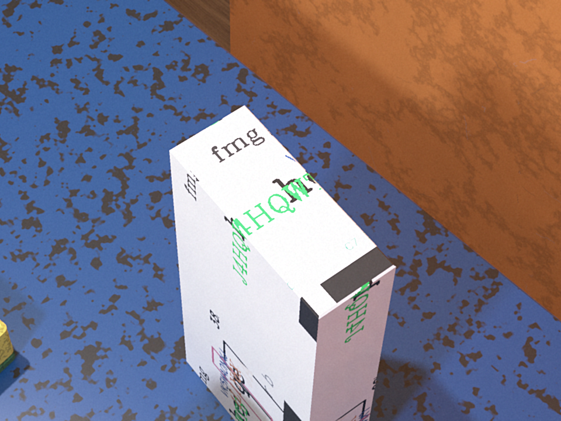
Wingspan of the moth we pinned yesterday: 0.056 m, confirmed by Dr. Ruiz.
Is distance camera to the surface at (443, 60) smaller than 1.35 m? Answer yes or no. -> Yes
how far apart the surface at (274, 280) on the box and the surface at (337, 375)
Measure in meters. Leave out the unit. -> 0.062
